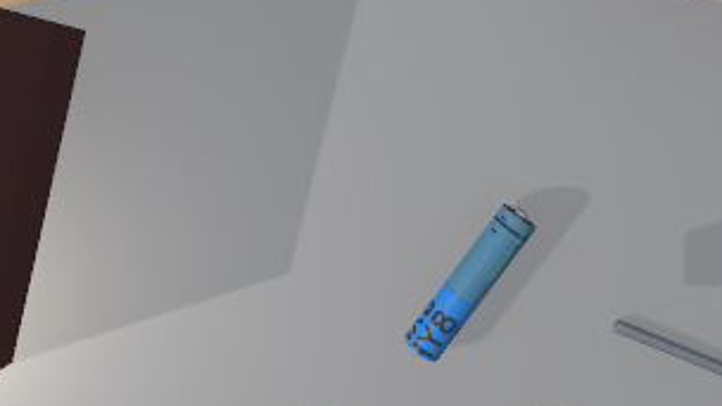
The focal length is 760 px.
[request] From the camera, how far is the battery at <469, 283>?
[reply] approx. 0.193 m
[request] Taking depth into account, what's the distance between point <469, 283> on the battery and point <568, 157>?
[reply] approx. 0.042 m
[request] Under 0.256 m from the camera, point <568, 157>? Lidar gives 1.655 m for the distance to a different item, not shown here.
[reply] yes
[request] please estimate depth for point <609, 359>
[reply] approx. 0.202 m
